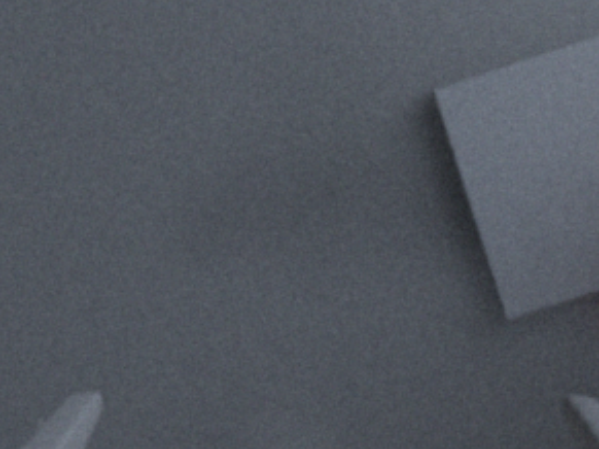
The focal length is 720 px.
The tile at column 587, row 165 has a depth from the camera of 160 millimetres.
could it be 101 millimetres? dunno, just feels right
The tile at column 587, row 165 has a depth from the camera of 160 millimetres.
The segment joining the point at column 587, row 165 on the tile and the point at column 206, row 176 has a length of 86 millimetres.
